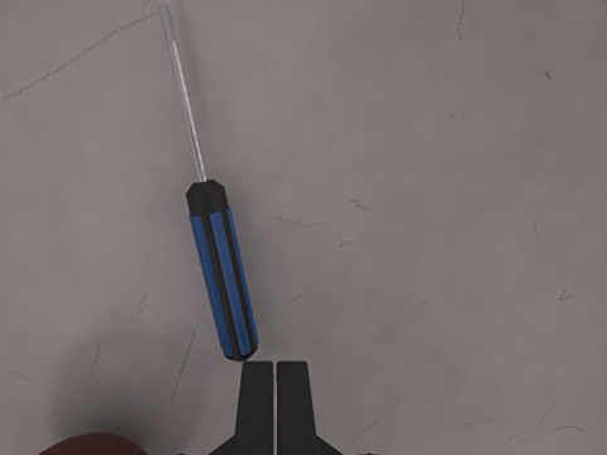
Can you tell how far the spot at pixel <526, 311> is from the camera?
I'd say 0.15 m.
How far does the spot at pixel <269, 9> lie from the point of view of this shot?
Approximately 0.108 m.
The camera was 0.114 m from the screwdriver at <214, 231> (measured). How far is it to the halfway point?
That comes to 0.057 m.
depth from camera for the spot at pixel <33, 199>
Depth: 0.115 m.
